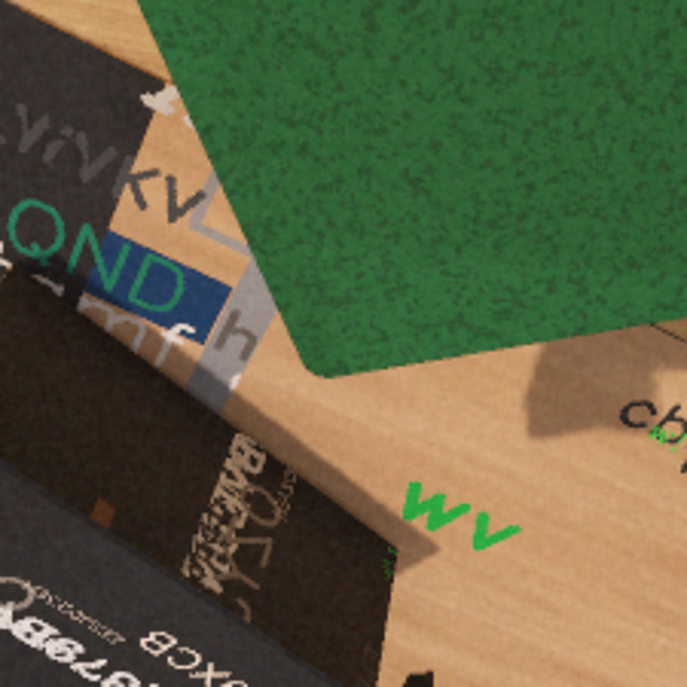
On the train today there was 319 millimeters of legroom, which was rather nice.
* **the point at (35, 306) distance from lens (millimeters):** 182
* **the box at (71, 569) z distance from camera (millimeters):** 175
